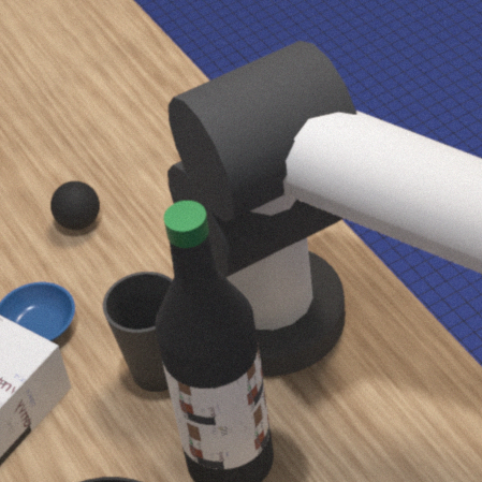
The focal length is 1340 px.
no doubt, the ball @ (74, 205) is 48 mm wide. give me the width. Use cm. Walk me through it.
Real size = 4.8 cm (your figure)
There's nothing to calculate: the width is 4.8 cm.
